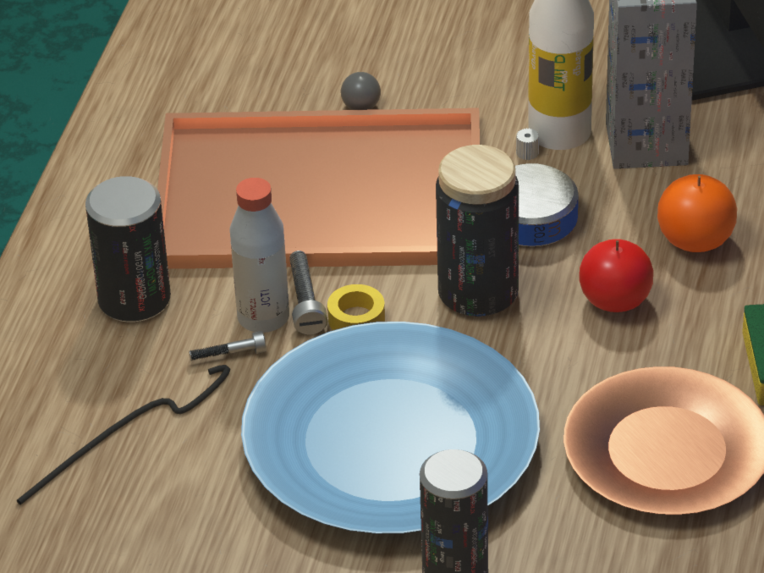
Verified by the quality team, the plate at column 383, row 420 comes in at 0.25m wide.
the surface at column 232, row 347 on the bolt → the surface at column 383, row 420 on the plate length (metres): 0.16
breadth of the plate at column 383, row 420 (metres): 0.25
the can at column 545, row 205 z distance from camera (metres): 2.59
